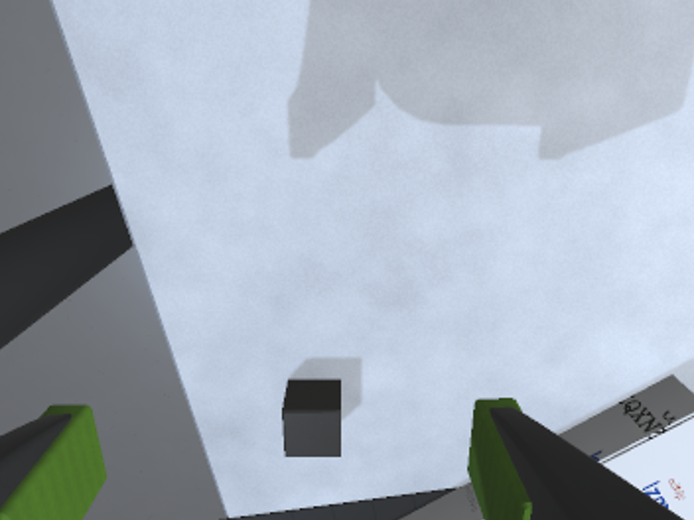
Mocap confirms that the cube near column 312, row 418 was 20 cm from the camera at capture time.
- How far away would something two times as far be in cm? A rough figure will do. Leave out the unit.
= 40
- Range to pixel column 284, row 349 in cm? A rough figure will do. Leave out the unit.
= 22
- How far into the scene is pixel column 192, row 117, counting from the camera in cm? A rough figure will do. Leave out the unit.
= 18
